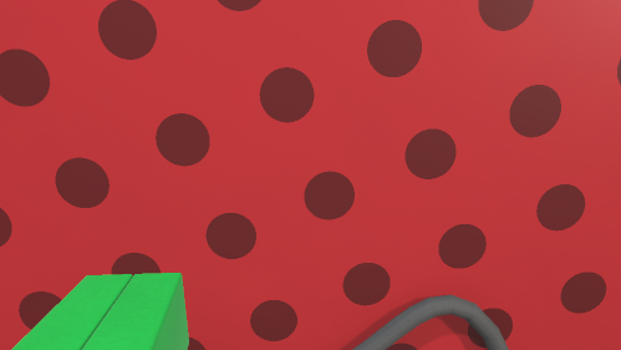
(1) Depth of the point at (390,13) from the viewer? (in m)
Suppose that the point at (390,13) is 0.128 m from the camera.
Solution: 0.128 m
